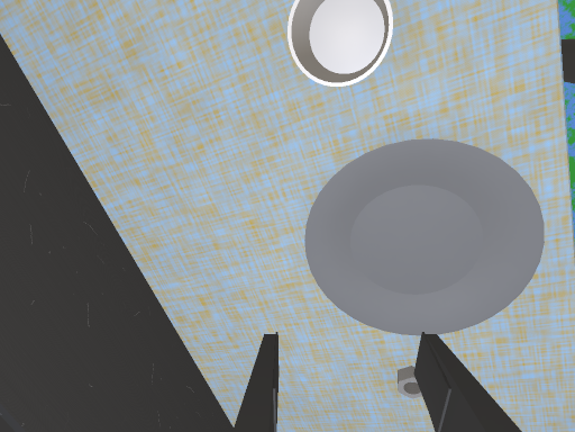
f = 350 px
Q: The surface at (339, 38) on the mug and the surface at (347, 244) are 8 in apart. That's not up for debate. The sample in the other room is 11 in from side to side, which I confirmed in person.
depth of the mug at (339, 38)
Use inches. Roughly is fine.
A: 12
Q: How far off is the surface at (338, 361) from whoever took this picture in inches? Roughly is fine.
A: 19
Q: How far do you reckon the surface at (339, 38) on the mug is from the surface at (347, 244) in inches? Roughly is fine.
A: 8
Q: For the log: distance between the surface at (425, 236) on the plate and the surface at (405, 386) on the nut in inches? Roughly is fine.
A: 9
